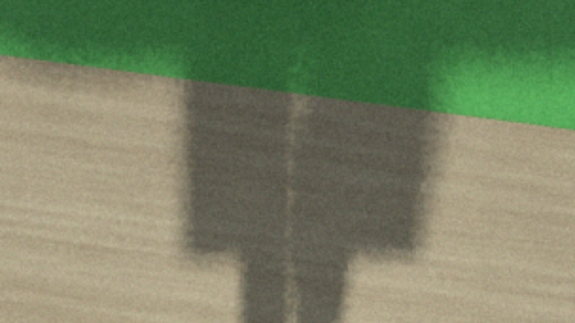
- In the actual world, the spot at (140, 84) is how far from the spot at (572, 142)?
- Approx. 86 mm.
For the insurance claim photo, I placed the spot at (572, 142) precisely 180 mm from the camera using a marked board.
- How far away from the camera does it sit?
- 180 mm.
